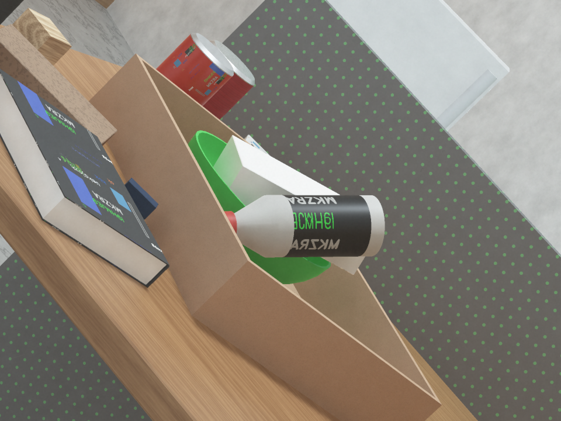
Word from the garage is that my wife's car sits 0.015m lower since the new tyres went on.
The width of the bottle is 0.06m.
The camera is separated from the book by 1.91m.
